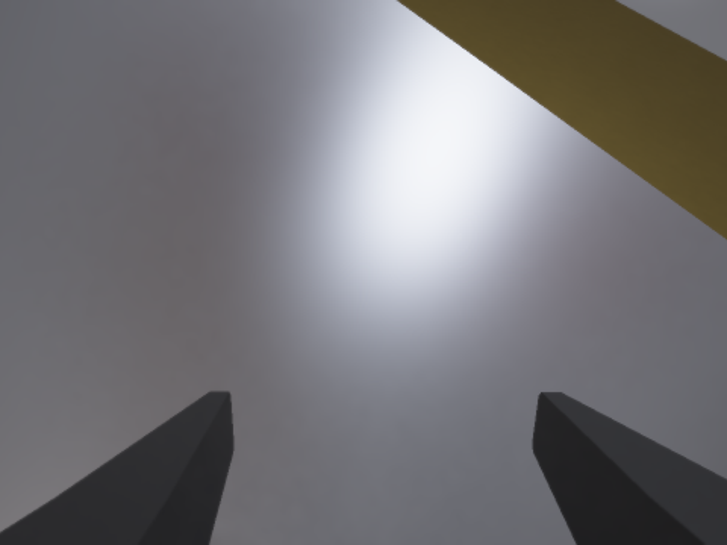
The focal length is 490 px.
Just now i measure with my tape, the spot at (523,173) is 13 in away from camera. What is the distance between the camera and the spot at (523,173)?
13 in
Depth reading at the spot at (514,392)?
8.4 in
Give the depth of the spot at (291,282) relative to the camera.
8.9 in
